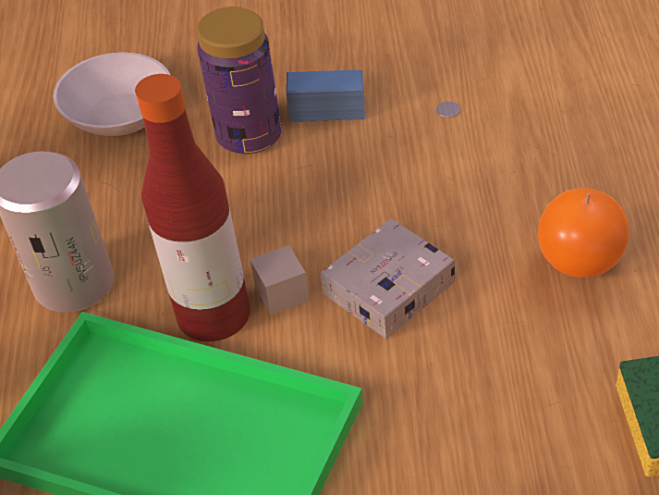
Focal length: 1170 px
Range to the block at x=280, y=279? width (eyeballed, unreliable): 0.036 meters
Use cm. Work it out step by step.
Real size ~ 4.2 cm
Opposite edges: (256, 288), (303, 270)
Apparent size = sqrt((303 - 256)**2 + (288 - 270)**2) = 50 px
Depth = focal length * real size / apparent size = 1170 * 4.2 / 50 = 98.3 cm
